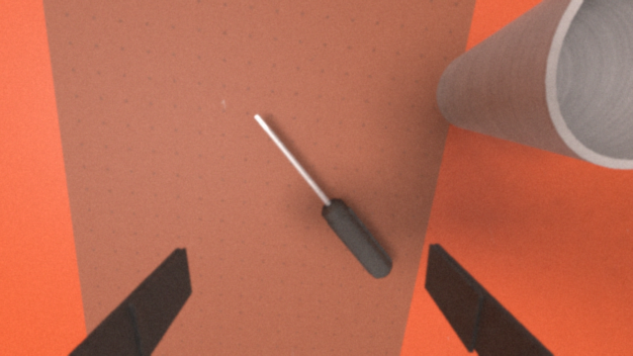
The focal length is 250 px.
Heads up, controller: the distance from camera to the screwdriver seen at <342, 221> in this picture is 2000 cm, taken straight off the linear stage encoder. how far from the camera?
2000 cm can't be right. It looks like about 15.4 cm.

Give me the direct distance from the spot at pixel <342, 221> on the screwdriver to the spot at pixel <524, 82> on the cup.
My estimate is 10.6 cm.

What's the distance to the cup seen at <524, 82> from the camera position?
The depth is 8.2 cm.

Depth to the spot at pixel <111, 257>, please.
I'd estimate 17.5 cm.

